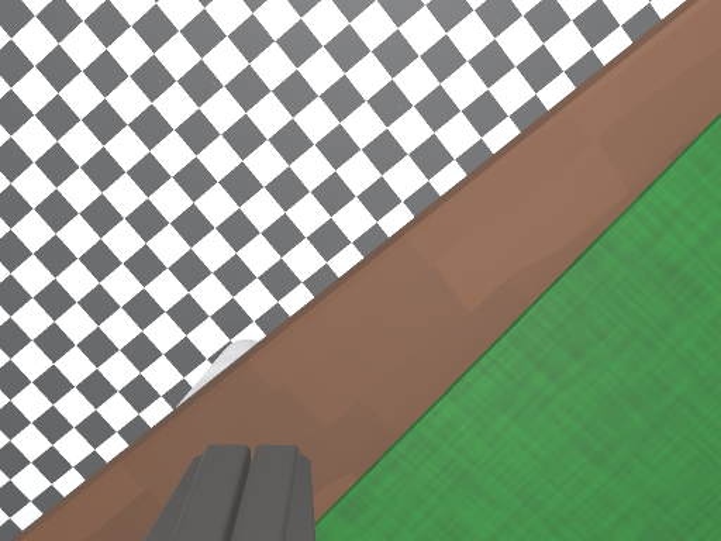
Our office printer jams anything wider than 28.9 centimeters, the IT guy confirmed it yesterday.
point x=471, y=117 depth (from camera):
82.4 centimeters
